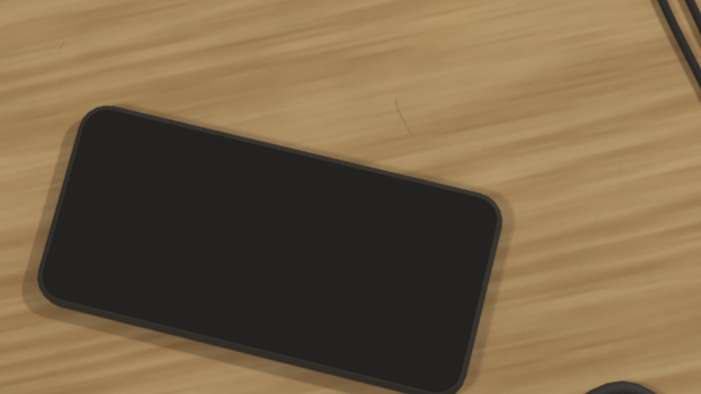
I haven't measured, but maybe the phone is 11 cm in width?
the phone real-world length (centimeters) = 15.6
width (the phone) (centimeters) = 7.6
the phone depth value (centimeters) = 66.5
